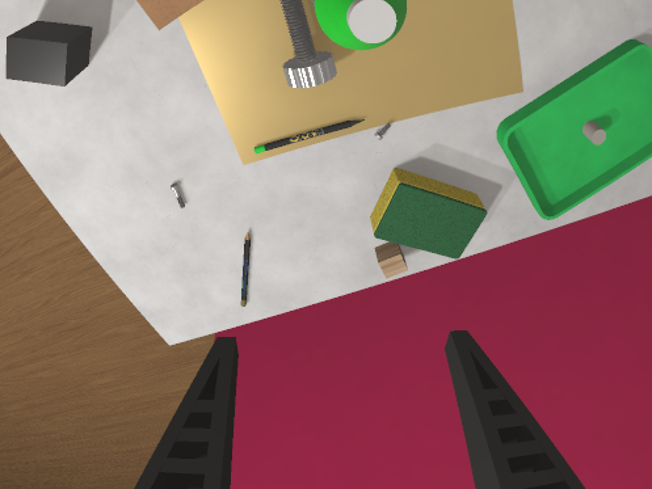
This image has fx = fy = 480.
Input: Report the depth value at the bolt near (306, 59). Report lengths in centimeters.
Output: 41.8
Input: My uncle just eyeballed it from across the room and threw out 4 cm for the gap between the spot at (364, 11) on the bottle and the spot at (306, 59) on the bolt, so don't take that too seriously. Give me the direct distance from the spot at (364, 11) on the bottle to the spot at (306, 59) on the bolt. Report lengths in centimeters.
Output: 15.3
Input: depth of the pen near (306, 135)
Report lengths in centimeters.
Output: 49.4
